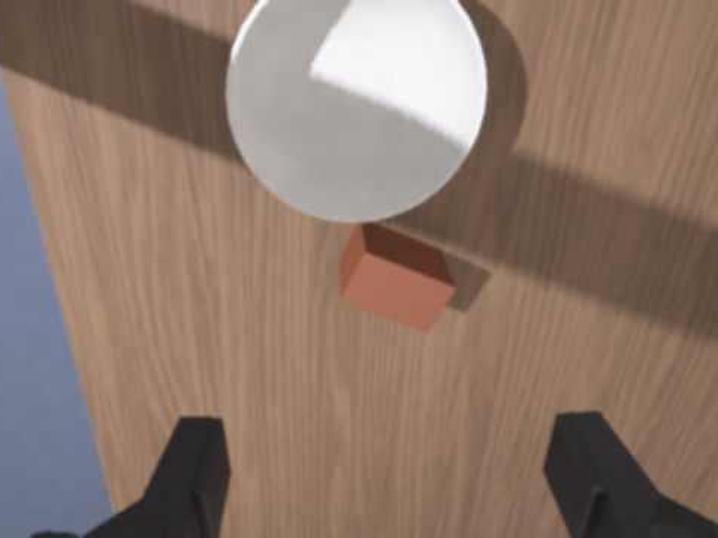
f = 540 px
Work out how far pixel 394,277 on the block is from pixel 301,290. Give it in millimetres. 120 millimeters
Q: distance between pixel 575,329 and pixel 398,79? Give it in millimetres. 310 millimeters
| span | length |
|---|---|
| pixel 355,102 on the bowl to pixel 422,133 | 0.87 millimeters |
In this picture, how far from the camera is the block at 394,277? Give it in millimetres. 437 millimeters
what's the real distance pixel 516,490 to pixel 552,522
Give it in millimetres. 80 millimeters
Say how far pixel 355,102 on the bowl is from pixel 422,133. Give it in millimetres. Roughly 60 millimeters. The 0.87 millimeters figure must have the wrong number or unit.
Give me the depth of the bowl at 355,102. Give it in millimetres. 437 millimeters
